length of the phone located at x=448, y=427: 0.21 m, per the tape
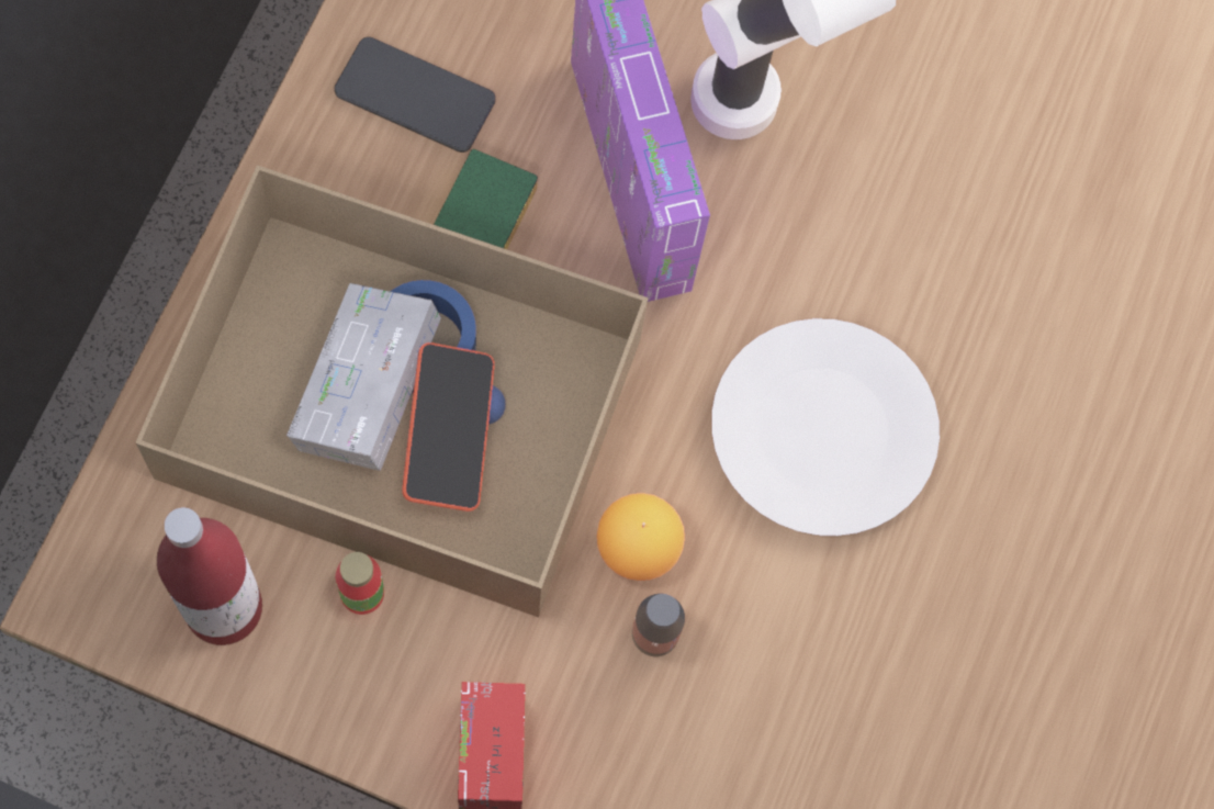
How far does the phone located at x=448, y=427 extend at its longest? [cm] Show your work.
Real size ~ 21.0 cm (your figure)
Answer: 21.0 cm
